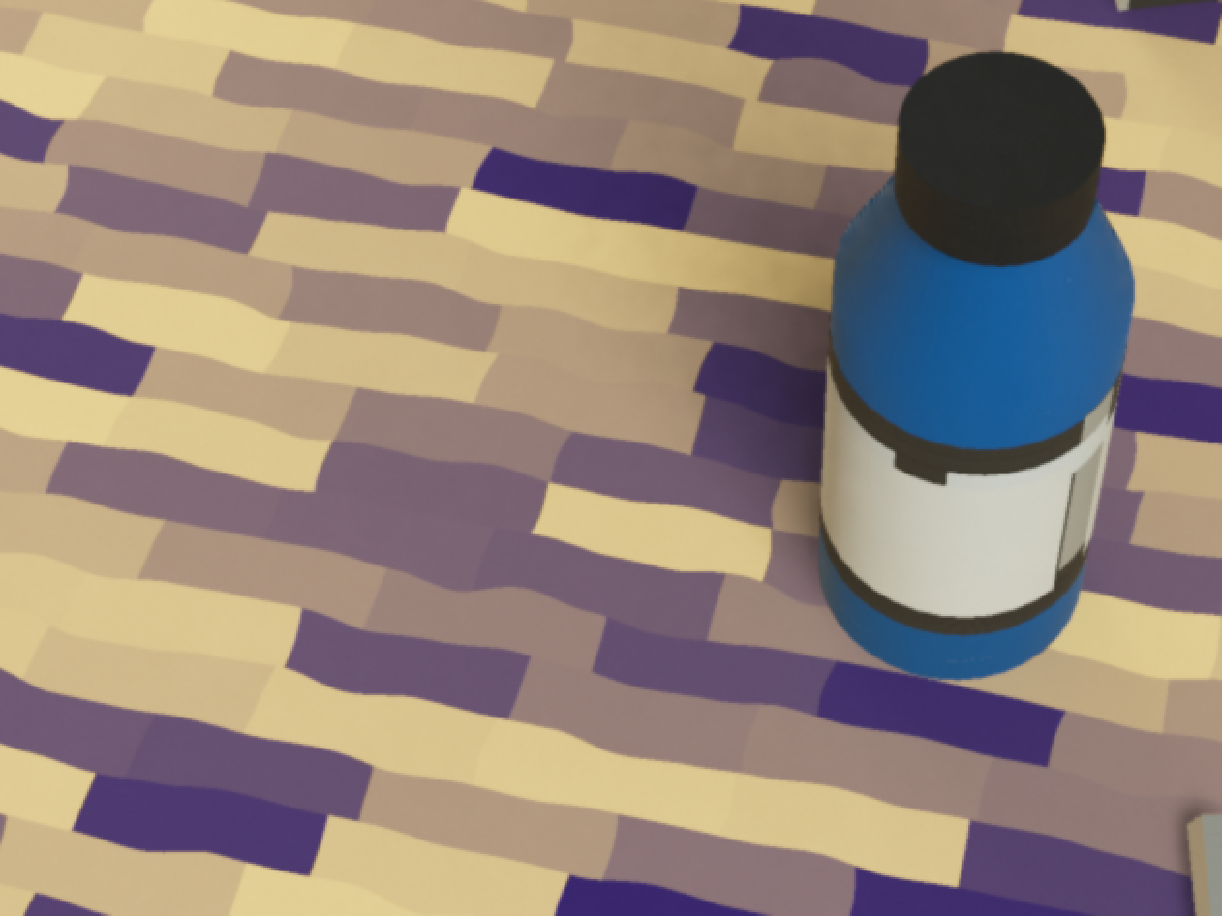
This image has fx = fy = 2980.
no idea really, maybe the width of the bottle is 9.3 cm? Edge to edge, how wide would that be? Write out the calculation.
Distance ≈ 45.7 cm
Edge pixels: (829, 356), (1119, 375)
Span in pixels = √((1119 - 829)² + (375 - 356)²) = 291 px
Physical span = distance × span in pixels / focal length = 45.7 × 291 / 2980 = 4.5 cm
